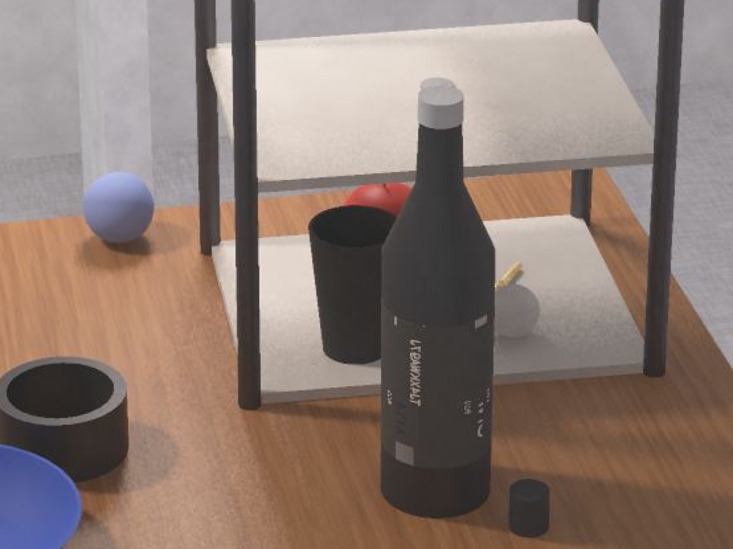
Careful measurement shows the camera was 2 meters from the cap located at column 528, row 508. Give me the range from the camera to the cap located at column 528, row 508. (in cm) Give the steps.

Distance from the camera ≈ 200.0 cm, as given
Answer: 200.0 cm
